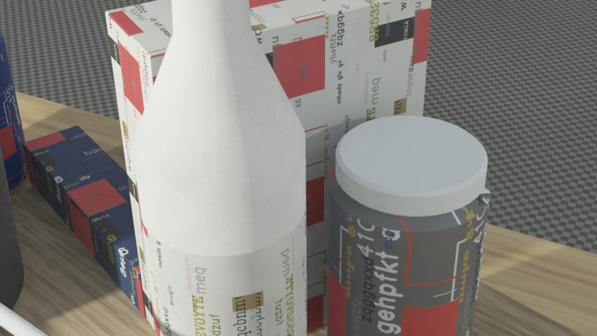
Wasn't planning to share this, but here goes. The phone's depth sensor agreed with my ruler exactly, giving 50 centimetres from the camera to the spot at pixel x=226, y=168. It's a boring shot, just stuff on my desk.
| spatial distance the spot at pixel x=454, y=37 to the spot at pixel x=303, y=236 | 315 centimetres |
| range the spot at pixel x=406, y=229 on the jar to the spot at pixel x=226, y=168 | 15 centimetres |
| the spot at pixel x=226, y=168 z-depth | 50 centimetres |
